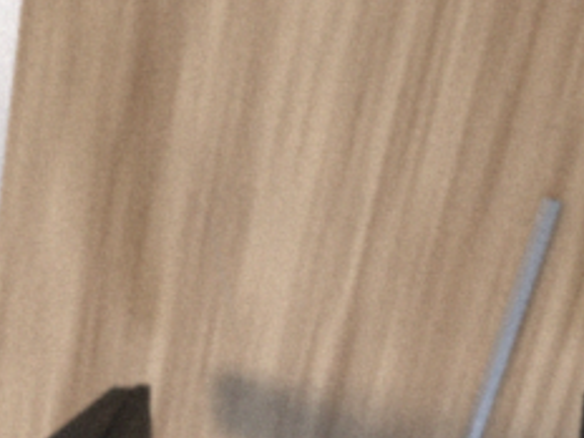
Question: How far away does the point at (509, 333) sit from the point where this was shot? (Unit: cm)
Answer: 13.7 centimetres

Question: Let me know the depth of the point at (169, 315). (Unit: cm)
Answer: 14 centimetres

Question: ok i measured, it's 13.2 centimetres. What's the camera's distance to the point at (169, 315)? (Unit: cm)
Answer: 13.2 centimetres

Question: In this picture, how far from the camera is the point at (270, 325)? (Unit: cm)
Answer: 13.2 centimetres

